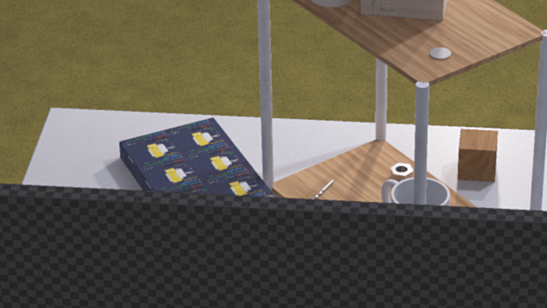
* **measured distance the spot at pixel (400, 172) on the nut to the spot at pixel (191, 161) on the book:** 0.27 m
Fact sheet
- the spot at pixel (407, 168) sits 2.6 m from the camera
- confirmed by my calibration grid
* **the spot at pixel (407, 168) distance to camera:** 2.6 m
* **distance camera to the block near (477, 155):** 2.58 m
